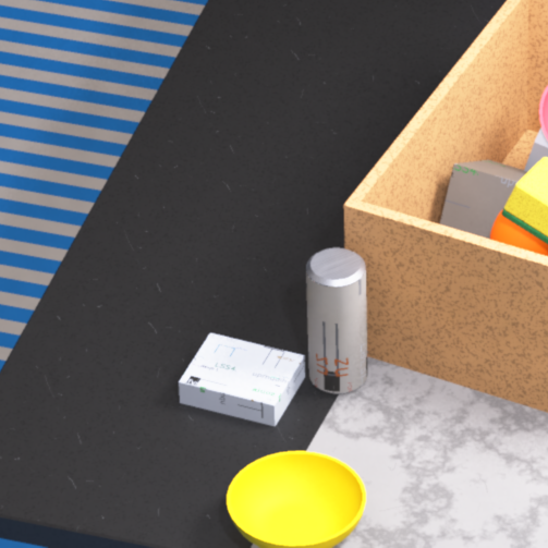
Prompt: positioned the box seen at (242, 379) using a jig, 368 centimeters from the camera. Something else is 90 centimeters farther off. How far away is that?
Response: That comes to 458 centimeters.

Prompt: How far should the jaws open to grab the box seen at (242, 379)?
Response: 10 centimeters wide.

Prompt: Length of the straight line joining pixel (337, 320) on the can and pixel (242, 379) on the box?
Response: It comes to 10 centimeters.

